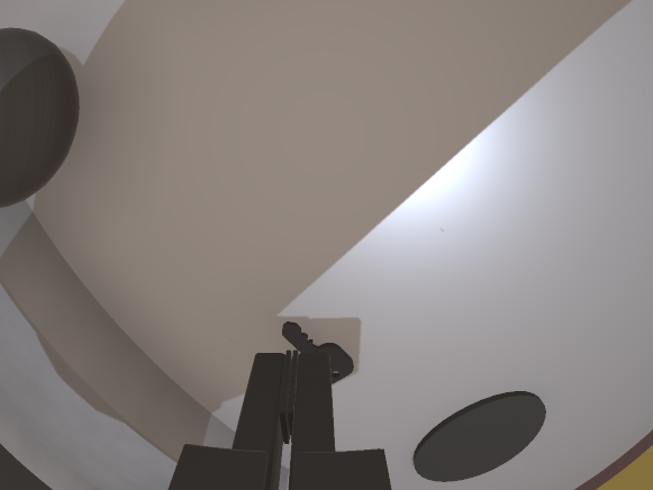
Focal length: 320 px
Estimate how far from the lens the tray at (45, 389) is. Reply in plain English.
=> It's about 151 mm away.
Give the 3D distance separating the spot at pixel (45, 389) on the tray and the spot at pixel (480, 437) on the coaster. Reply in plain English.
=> Estimated: 300 mm.
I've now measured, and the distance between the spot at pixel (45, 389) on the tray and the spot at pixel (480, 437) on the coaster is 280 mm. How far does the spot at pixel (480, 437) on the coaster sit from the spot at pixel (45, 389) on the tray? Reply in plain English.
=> It's 280 mm, as stated.
